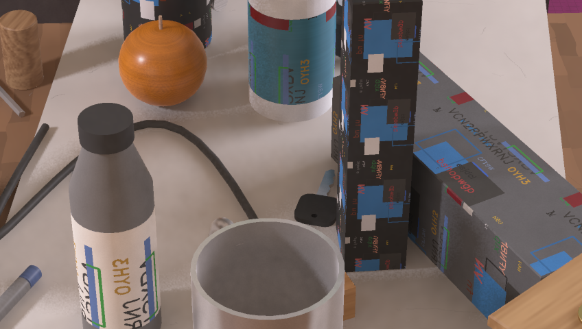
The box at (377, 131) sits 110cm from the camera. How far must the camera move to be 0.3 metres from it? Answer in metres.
0.8
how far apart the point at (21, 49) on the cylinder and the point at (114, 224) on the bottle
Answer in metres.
0.352
